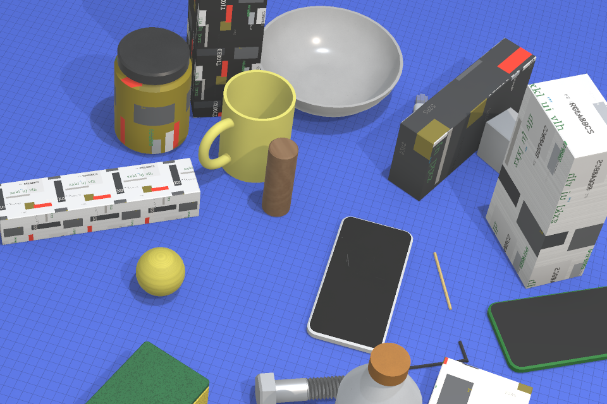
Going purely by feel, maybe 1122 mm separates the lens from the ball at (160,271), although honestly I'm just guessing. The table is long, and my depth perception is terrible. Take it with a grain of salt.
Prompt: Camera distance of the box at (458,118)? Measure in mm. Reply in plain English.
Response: The depth at the box at (458,118) is 1295 mm.

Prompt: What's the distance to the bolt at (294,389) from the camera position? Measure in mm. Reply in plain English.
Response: The depth of the bolt at (294,389) is 1144 mm.

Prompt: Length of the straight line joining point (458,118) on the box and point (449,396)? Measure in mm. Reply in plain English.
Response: Measured point to point, point (458,118) on the box and point (449,396) are 288 mm apart.

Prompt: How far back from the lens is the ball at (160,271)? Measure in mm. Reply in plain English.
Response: Relative to the camera, the ball at (160,271) sits at a depth of 1192 mm.

